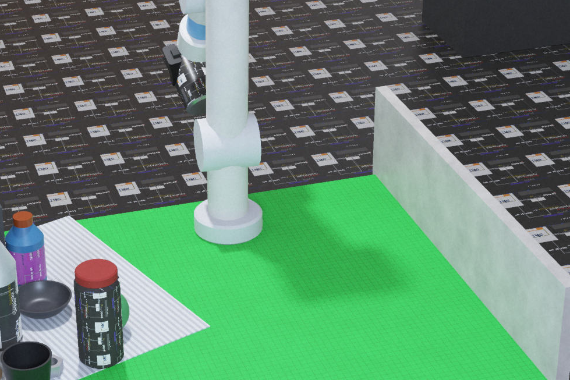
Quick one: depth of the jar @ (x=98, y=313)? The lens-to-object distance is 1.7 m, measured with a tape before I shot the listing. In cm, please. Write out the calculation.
Depth = 170.0 cm (your figure)
No estimate is needed, so the answer is 170.0 cm.
